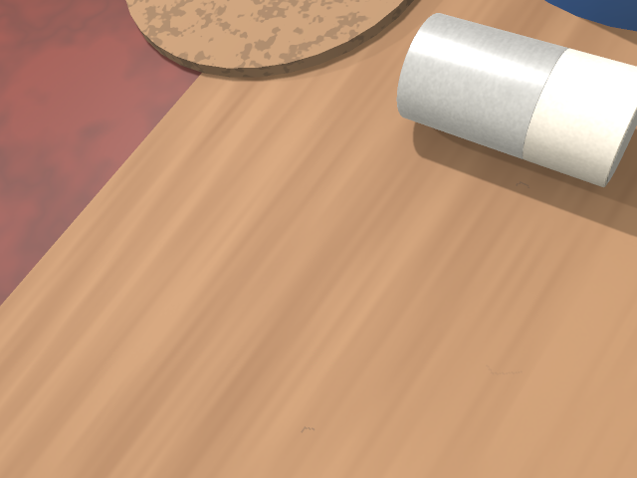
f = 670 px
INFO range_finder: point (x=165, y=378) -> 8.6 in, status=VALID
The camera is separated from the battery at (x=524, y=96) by 8 in.
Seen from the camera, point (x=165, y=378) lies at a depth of 8.6 in.
